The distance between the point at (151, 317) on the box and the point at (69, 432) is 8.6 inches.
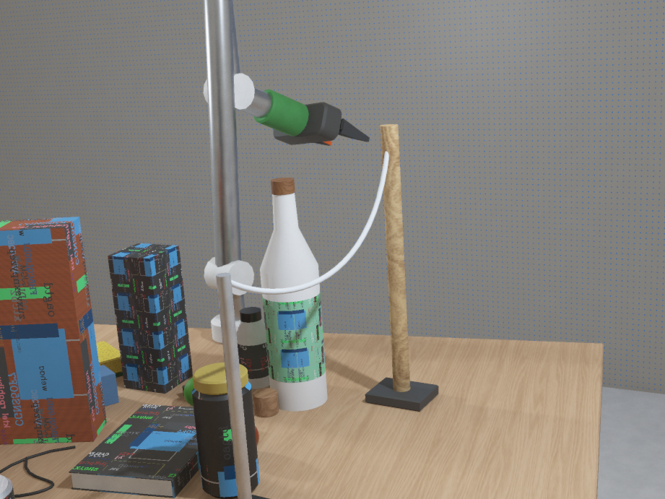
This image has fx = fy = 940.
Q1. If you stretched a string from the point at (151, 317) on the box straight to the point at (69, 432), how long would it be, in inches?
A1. 8.6 inches

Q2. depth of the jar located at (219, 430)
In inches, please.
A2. 44.1 inches

